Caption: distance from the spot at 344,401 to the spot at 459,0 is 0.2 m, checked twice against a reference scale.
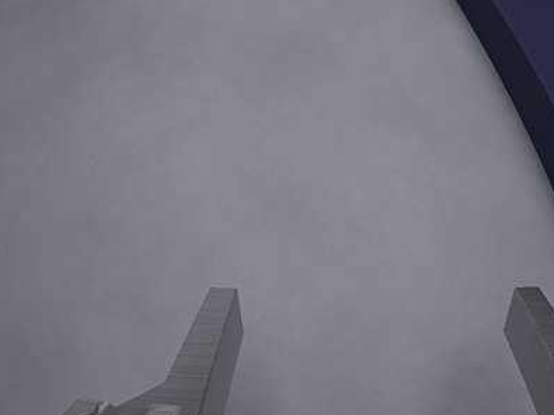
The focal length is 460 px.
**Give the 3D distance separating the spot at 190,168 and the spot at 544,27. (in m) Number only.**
0.193

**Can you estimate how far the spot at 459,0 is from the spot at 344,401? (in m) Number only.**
0.2

